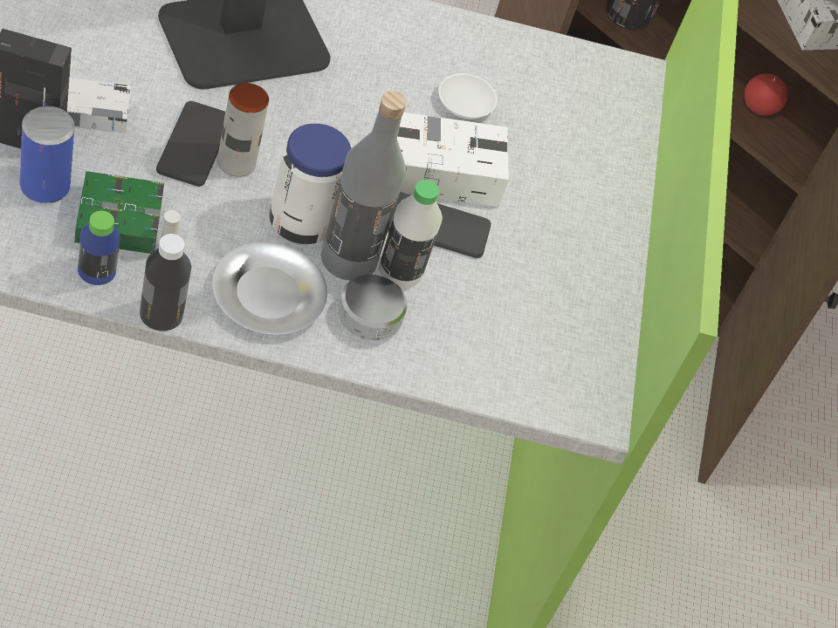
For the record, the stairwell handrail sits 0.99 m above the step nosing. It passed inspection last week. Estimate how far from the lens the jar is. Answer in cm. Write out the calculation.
Actual size ≈ 7.8 cm
Endpoints: (277, 174), (336, 191)
Size in the image = √((336 − 277)² + (191 − 174)²) = 61 px
Focal length ≈ 1750 px
Depth = focal length × actual size / size in the image = 1750 × 7.8 / 61 = 223.8 cm
